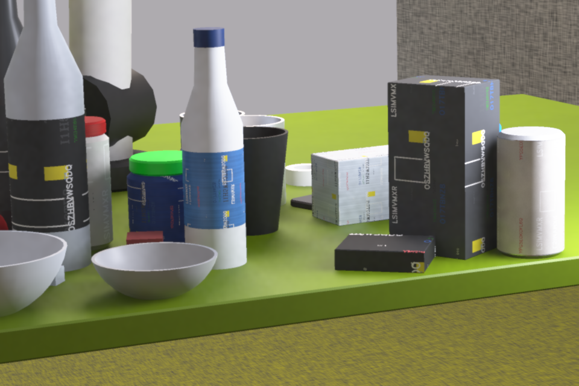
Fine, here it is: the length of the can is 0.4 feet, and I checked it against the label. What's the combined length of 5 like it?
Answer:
2 feet
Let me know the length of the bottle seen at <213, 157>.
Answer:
approximately 0.7 feet
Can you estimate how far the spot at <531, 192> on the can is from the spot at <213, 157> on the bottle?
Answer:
approximately 0.9 feet
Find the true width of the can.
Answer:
approximately 0.2 feet
